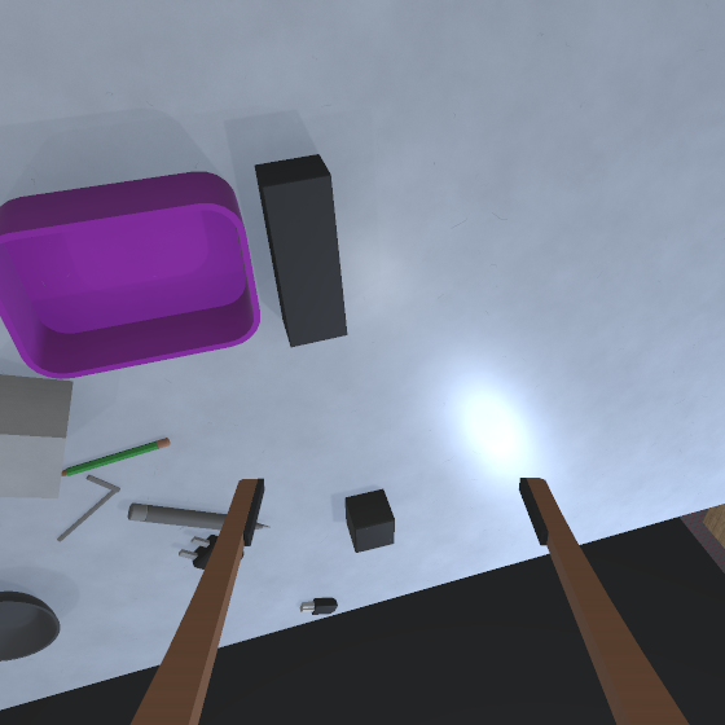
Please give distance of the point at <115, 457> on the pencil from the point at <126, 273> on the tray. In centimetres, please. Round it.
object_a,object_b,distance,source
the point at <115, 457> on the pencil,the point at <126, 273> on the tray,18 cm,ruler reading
18 cm

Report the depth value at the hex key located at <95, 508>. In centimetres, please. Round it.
Roughly 58 cm

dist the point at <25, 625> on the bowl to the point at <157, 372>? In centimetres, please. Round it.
Roughly 35 cm

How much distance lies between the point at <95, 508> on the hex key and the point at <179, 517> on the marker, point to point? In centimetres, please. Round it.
Roughly 8 cm

